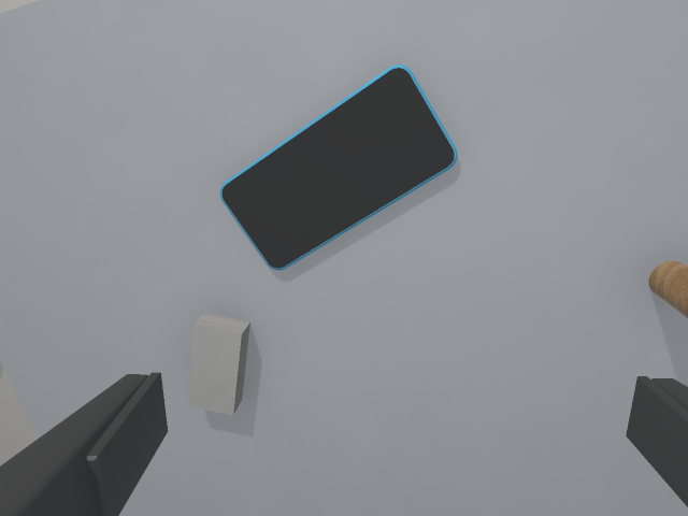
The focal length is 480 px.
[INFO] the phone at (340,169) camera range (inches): 12
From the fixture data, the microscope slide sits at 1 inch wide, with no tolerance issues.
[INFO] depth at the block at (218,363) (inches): 14
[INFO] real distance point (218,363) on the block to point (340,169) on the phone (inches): 7
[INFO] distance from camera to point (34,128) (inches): 13
